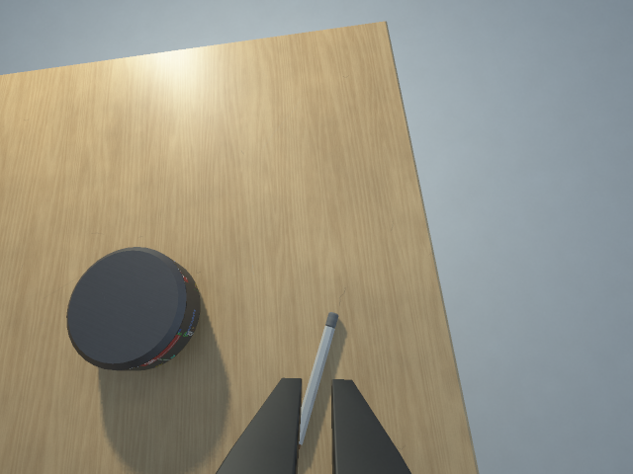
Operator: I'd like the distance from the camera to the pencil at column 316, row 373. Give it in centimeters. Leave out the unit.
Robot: 27.2
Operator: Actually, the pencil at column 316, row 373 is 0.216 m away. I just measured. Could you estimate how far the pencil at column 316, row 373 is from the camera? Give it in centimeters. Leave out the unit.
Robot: 21.6
